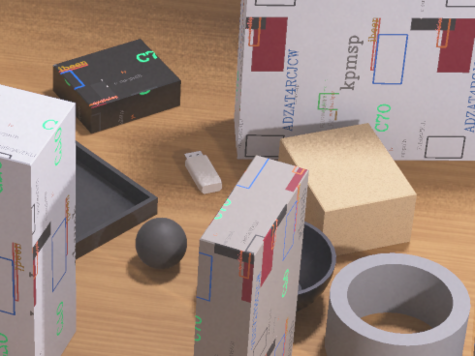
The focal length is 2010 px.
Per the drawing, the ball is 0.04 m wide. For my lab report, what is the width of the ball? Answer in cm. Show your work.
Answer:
True size: about 4.0 cm (given)
So the width is 4.0 cm.
